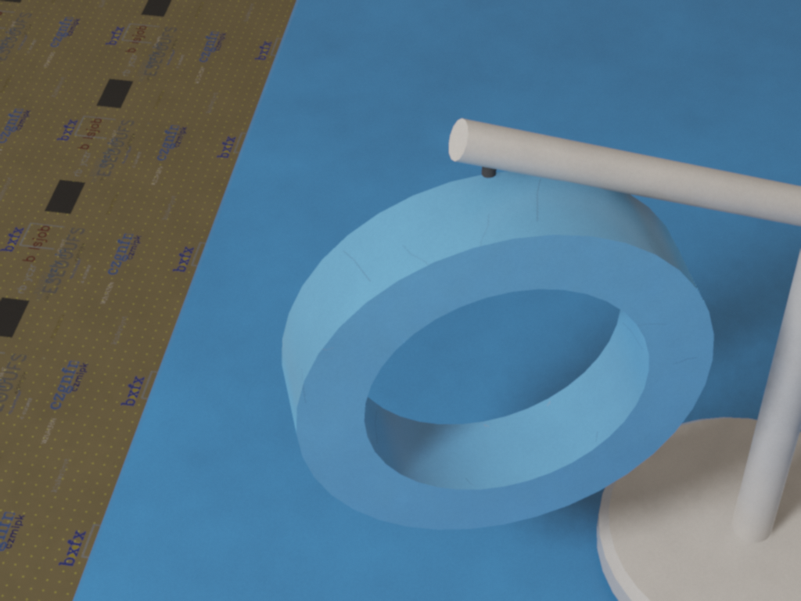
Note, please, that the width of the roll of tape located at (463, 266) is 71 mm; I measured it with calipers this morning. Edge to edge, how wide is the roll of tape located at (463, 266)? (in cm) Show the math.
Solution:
Real size ≈ 7.1 cm (given)
There's nothing to calculate: the width is 7.1 cm.
